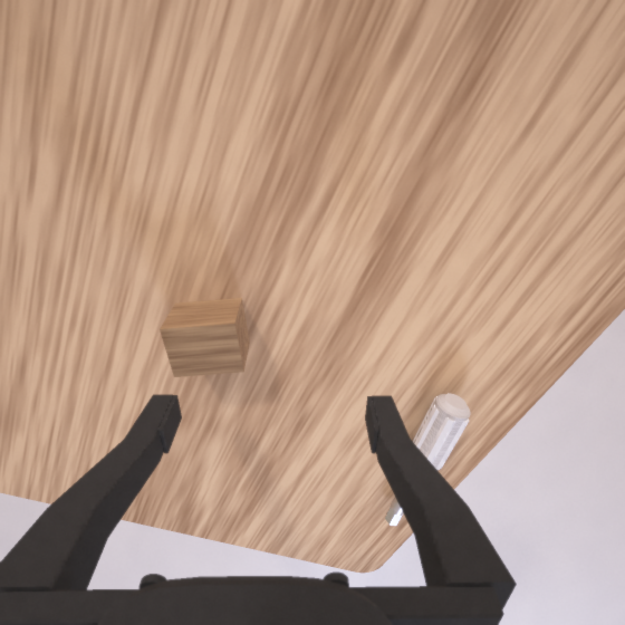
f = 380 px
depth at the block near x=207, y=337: 14 cm
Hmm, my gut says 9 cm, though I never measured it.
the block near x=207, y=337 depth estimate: 14 cm
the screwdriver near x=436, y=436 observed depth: 18 cm
